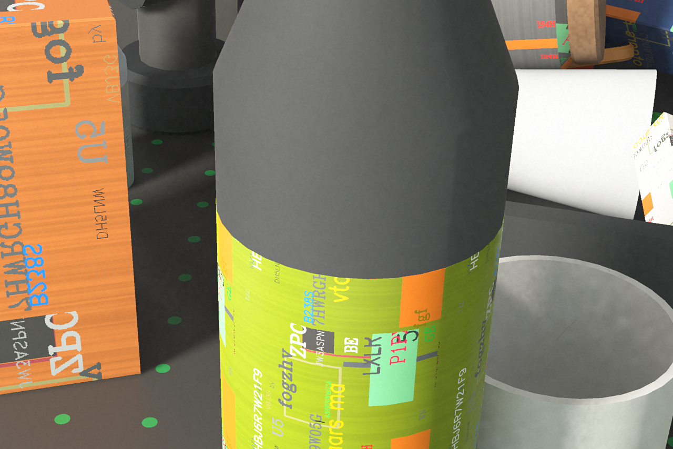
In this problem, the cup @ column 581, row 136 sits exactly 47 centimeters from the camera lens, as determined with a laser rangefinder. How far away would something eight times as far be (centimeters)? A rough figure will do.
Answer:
376 centimeters.
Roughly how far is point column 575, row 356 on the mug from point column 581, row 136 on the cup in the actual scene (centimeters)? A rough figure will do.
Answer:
About 13 centimeters.
